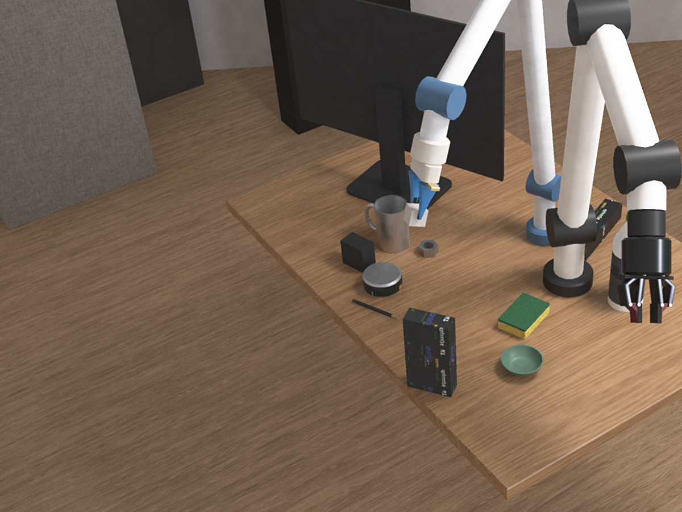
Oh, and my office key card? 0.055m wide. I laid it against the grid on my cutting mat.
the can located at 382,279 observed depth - 2.2m
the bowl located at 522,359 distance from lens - 2m
